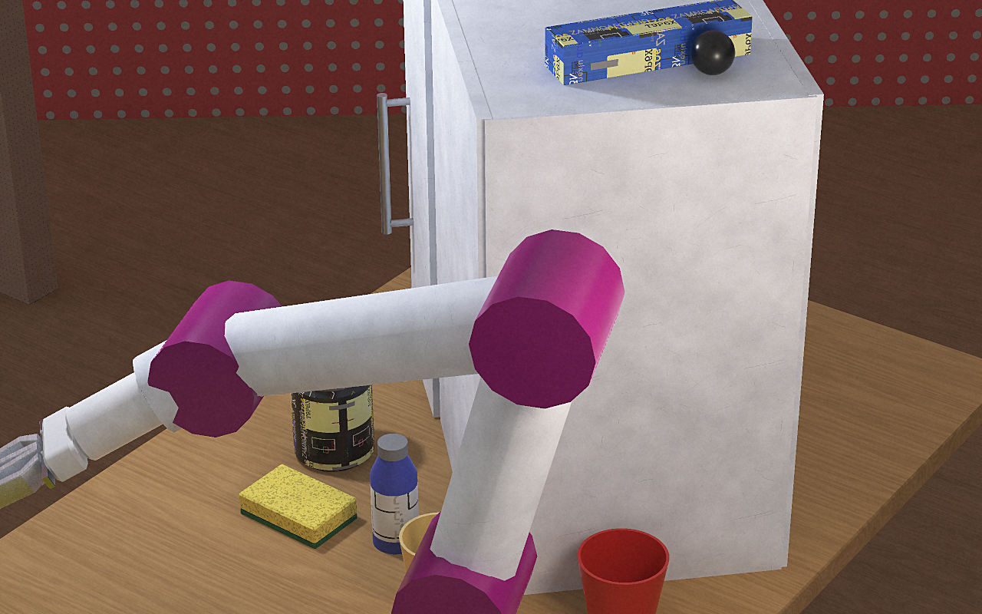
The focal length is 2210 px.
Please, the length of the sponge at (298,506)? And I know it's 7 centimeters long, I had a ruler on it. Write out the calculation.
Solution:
Physical size ≈ 7.0 cm (as stated)
So the length is 7.0 cm.
